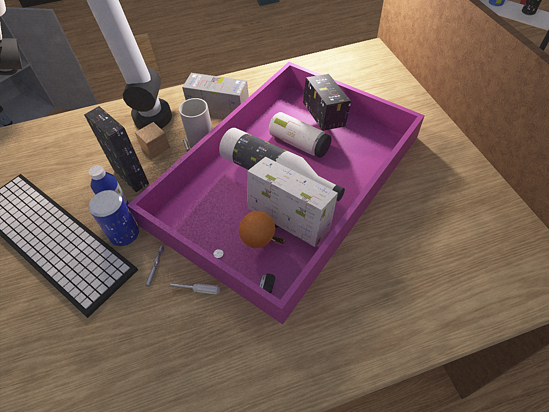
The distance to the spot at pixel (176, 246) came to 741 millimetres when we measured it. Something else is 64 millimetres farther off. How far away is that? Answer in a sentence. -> Going by the figure you gave, it's 805 millimetres.
